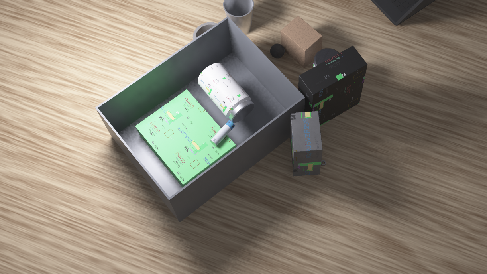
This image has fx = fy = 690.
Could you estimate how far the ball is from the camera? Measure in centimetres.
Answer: 184 centimetres
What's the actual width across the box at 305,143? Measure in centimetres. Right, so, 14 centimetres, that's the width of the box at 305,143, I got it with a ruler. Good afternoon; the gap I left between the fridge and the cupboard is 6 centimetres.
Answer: 14 centimetres
